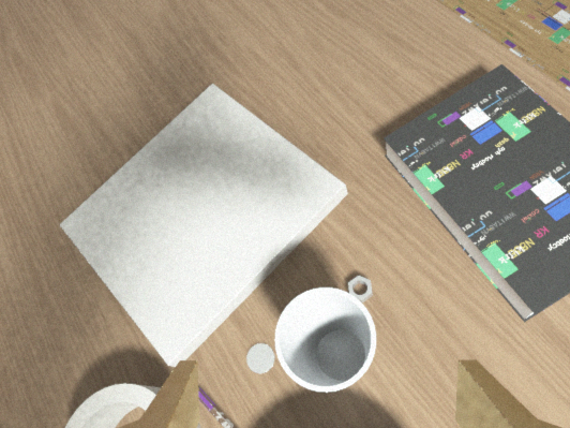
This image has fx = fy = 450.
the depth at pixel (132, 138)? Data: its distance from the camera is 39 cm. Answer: 39 cm
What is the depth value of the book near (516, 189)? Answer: 27.2 cm
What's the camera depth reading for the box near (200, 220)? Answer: 32.3 cm
